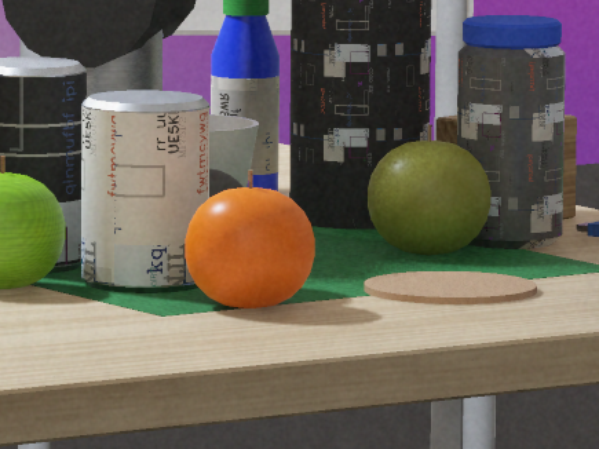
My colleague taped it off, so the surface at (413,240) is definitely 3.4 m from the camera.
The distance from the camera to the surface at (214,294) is 3.2 m.
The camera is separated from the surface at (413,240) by 3.4 m.
